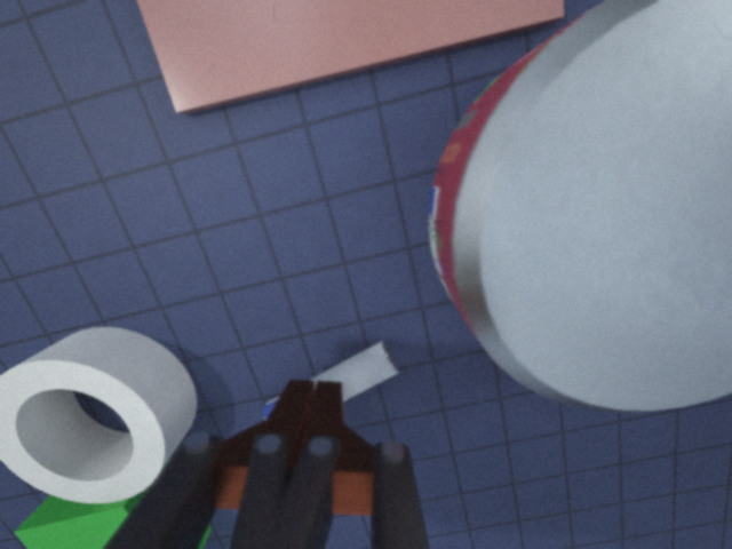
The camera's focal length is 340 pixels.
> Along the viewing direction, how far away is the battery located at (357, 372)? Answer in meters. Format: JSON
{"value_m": 0.099}
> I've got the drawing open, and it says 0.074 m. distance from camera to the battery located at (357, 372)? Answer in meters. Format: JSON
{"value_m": 0.074}
